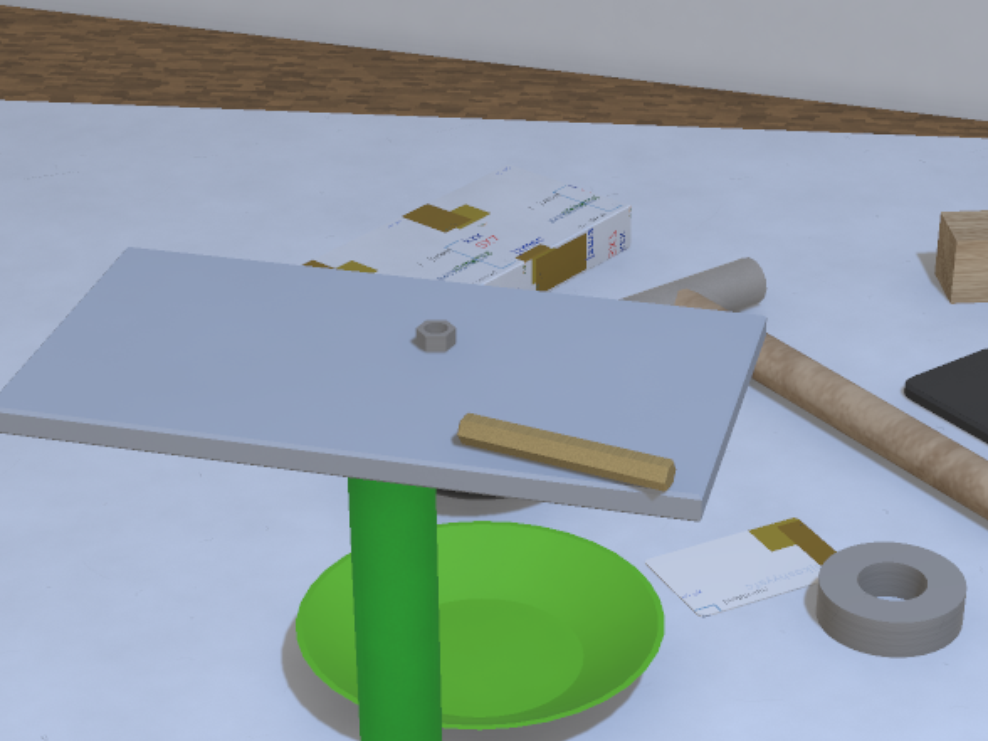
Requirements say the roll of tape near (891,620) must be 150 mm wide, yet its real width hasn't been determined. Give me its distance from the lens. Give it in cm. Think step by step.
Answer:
Physical span ≈ 6.6 cm
Edge pixels: (817, 599), (965, 599)
Span in the image = 965 − 817 = 148 px
Focal length ≈ 2430 px
Depth = focal length × physical span / span in the image = 2430 × 6.6 / 148 = 108.4 cm
